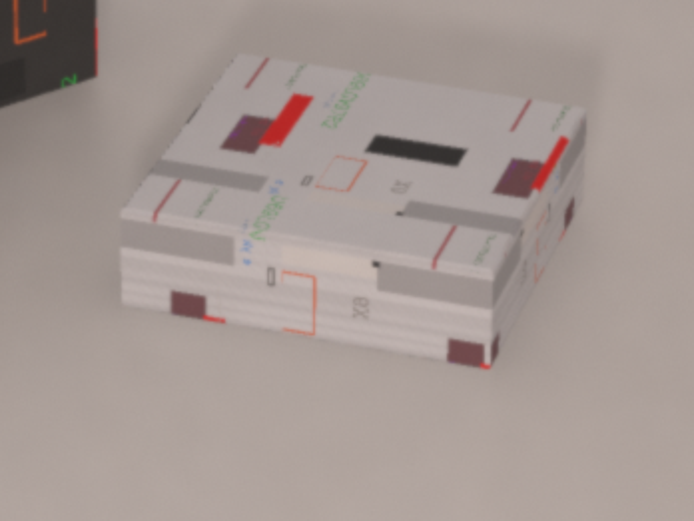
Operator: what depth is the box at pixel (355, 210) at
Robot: around 906 millimeters
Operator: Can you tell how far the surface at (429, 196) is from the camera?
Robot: around 912 millimeters
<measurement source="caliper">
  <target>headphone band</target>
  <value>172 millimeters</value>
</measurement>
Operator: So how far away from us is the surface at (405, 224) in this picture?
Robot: around 901 millimeters
